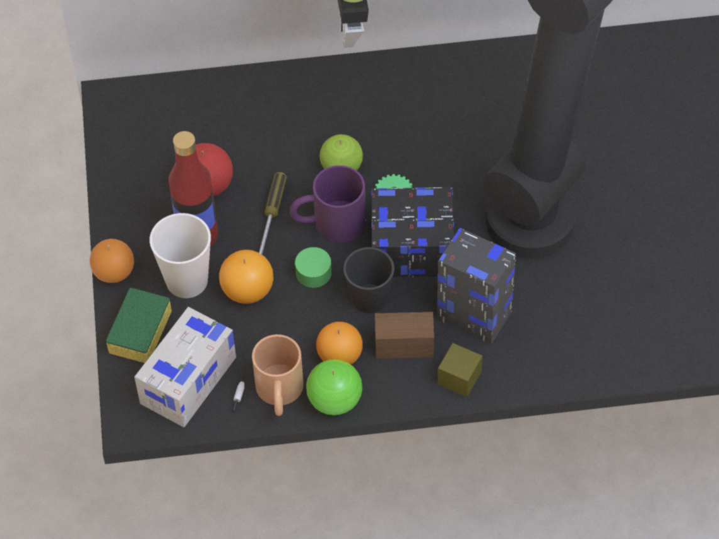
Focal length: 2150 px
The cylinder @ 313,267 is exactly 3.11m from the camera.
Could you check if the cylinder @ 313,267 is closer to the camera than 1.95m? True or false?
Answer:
False.
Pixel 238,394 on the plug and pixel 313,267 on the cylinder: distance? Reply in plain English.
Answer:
The vector from pixel 238,394 on the plug to pixel 313,267 on the cylinder has a length of 0.23m.
